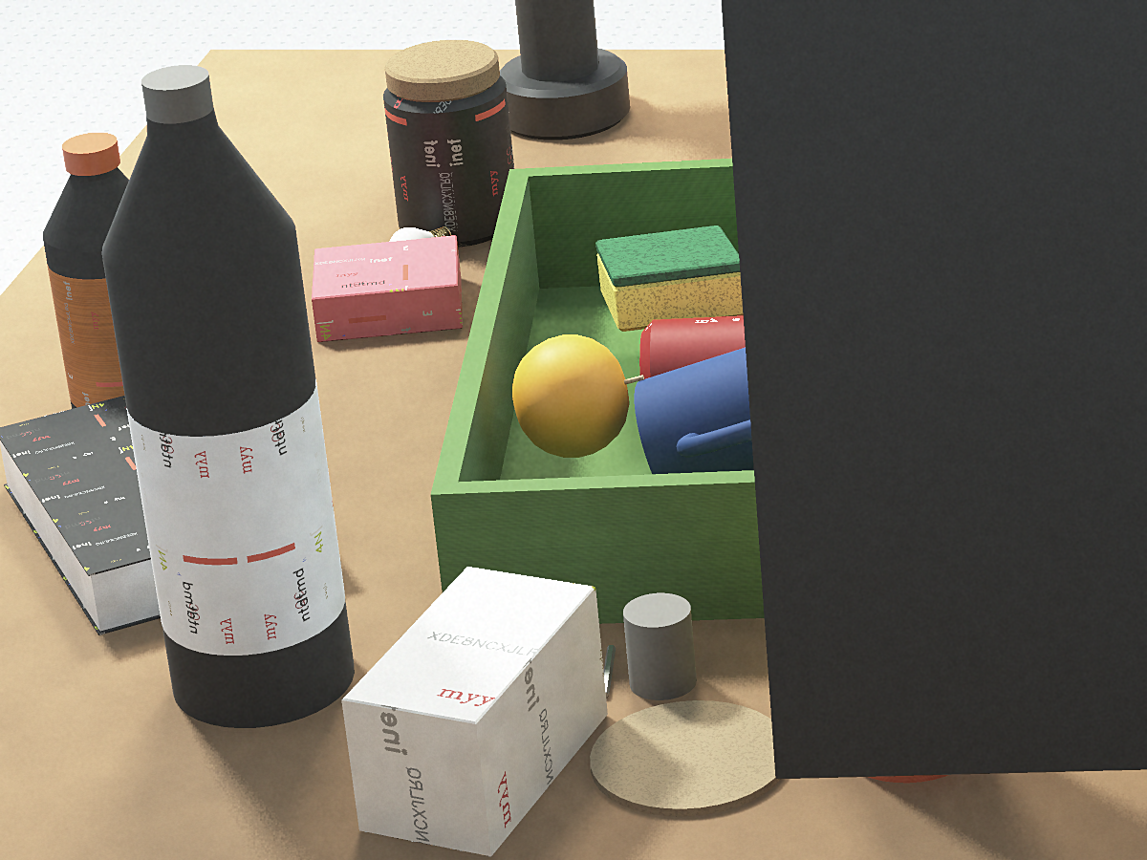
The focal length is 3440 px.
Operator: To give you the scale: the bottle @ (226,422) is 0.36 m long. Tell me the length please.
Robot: 0.36 m
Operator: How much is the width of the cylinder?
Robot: 0.04 m
